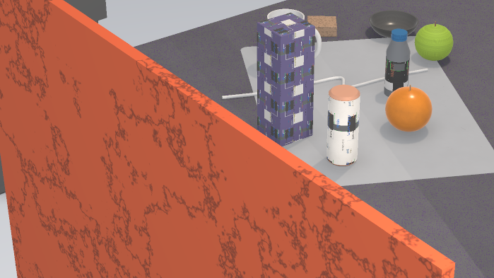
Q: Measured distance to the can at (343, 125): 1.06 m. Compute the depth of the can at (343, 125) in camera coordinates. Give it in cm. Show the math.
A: Depth: about 106.0 cm (from the question)
So the depth is 106.0 cm.
